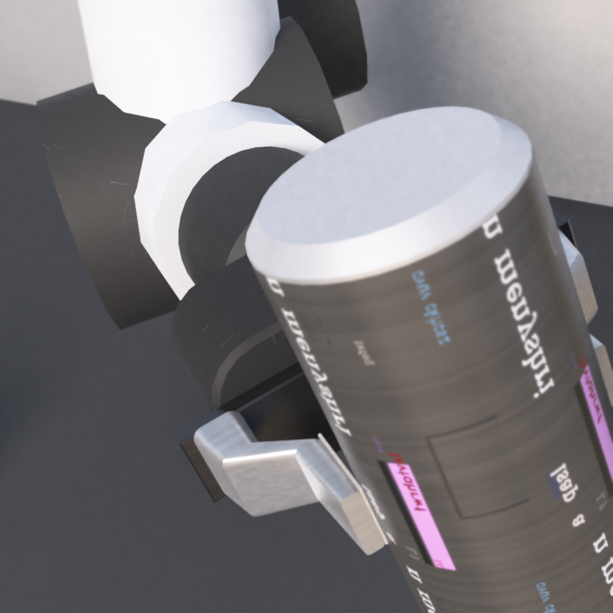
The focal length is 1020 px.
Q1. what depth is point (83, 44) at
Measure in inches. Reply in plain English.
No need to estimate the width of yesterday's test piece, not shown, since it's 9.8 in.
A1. Its depth is about 39 in.

